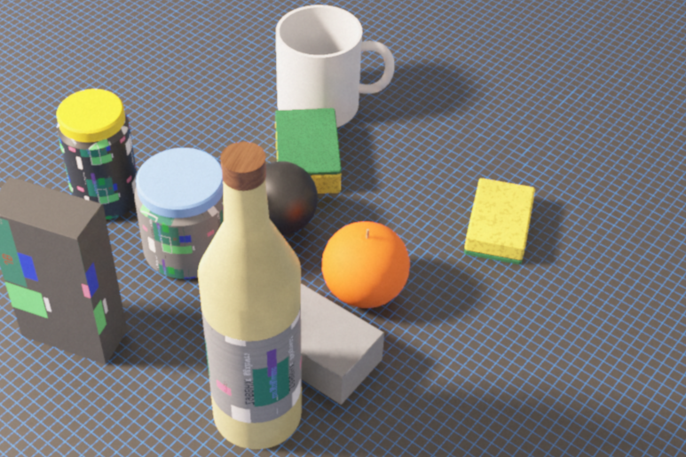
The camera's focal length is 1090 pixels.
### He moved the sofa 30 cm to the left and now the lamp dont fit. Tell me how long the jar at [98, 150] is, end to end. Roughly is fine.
approximately 13 cm

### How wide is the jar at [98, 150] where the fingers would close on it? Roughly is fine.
approximately 7 cm

